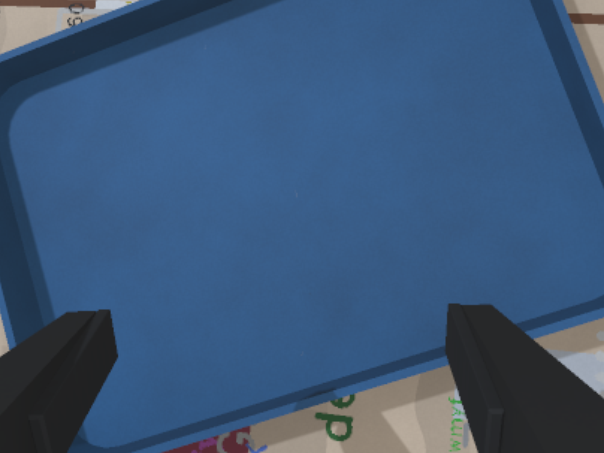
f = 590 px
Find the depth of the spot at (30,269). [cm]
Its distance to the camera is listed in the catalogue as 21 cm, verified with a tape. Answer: 21
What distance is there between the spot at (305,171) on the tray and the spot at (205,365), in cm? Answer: 7.3
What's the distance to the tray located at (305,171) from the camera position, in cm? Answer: 19.7
